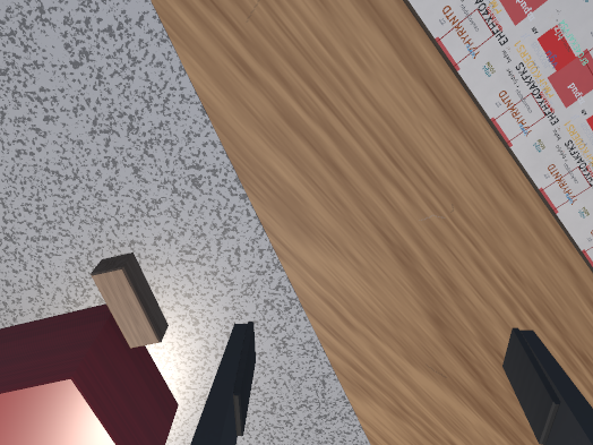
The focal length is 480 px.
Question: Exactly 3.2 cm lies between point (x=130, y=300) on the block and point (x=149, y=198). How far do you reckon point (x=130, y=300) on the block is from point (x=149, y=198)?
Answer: 3.2 cm.

